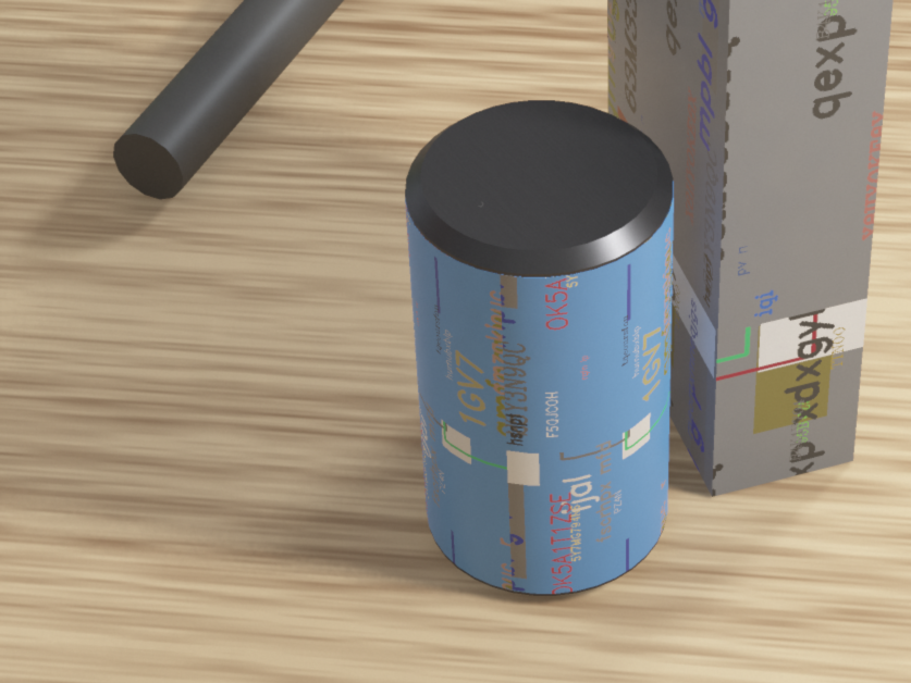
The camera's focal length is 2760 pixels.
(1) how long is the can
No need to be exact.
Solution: Around 13 centimetres
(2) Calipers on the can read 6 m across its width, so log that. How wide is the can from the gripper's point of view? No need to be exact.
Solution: 6 m can't be right. It looks like about 6 centimetres.
